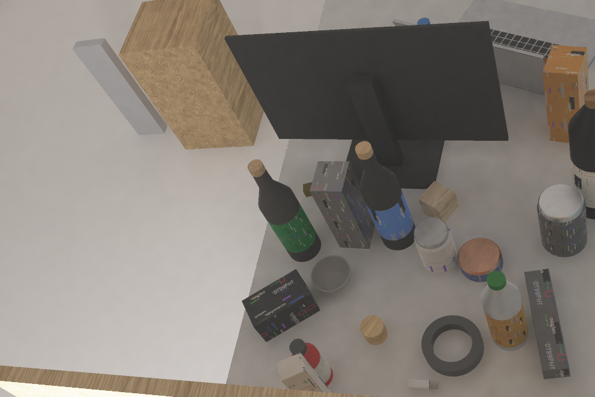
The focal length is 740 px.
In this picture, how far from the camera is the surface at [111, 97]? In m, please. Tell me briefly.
3.2 meters or so.
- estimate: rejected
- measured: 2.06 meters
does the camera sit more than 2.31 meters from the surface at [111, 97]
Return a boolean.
false
